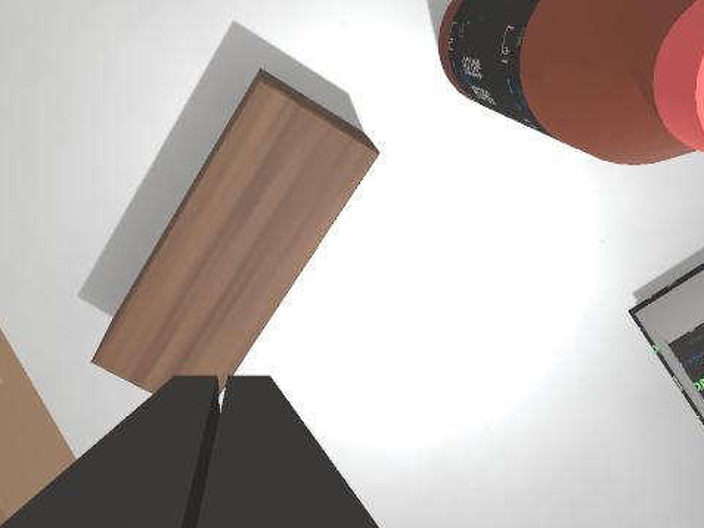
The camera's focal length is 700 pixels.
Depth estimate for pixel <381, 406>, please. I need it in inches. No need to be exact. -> about 12 inches
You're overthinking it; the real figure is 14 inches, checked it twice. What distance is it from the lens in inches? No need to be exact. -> 14 inches
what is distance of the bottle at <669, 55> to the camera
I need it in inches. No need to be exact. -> about 6 inches
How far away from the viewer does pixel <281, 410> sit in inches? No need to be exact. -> about 4 inches
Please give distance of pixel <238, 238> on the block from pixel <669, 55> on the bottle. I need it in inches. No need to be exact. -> about 7 inches
